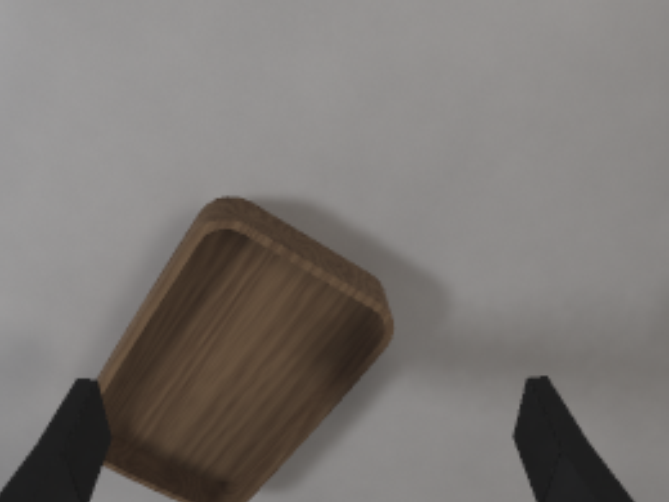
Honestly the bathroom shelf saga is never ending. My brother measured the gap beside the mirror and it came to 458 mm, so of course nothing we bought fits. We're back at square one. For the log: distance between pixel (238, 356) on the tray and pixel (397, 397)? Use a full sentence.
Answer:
Measured point to point, pixel (238, 356) on the tray and pixel (397, 397) are 56 mm apart.
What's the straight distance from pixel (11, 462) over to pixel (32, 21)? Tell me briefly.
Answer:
Between pixel (11, 462) and pixel (32, 21), the distance is 166 mm.
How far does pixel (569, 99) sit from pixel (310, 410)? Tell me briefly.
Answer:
Between pixel (310, 410) and pixel (569, 99), the distance is 124 mm.
